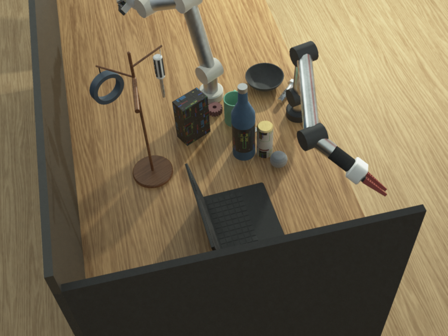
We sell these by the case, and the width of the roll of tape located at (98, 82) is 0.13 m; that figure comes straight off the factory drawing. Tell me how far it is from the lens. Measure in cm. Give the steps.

Actual size = 13.0 cm, as given
Endpoints: (94, 99), (119, 74)
Apparent size = sqrt((119 - 94)^2 + (99 - 74)^2) = 35 px
Focal length ≈ 630 px
Depth = focal length * actual size / apparent size = 630 * 13.0 / 35 = 234.0 cm
